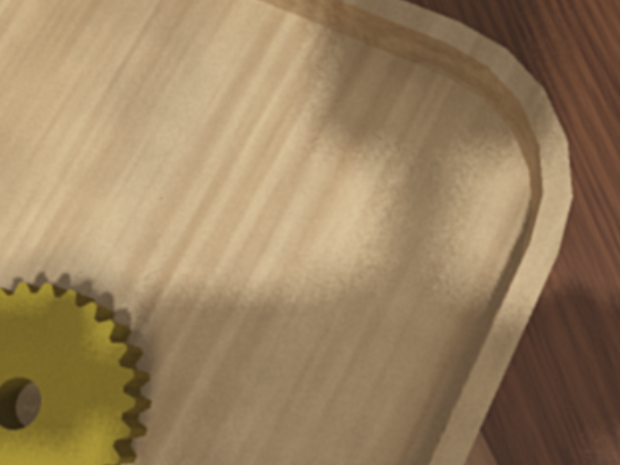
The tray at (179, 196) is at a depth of 20.9 centimetres.
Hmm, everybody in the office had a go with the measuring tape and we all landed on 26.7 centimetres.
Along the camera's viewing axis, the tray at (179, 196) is 26.7 centimetres out.
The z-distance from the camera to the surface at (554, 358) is 24.6 centimetres.
